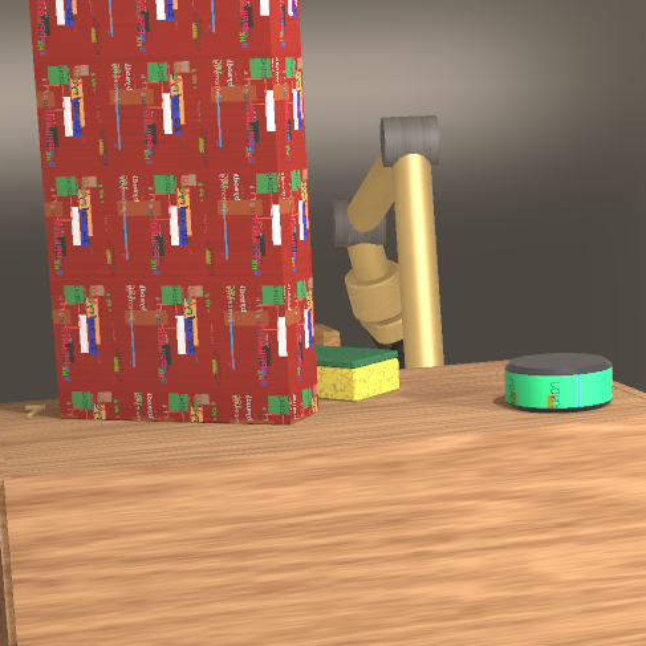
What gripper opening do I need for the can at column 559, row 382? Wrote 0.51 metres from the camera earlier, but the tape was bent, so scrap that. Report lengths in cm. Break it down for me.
Distance from the camera ≈ 140.6 cm
Endpoints: (506, 383), (612, 383)
Apparent size = 612 - 506 = 106 px
Focal length ≈ 1810 px
Real size = distance from the camera × apparent size / focal length = 140.6 × 106 / 1810 = 8.2 cm
